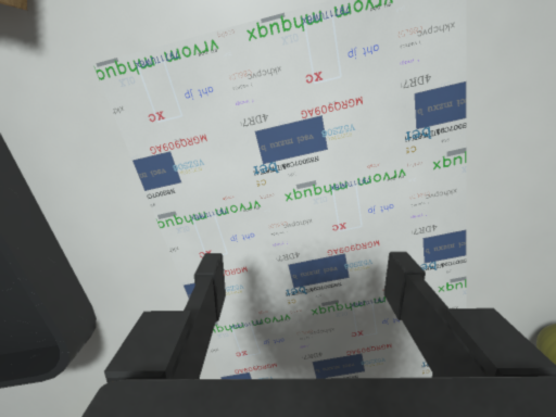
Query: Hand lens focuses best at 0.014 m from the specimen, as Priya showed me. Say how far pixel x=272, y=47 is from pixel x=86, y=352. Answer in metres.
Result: ~0.278 metres
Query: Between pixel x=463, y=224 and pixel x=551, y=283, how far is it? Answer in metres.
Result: ~0.092 metres
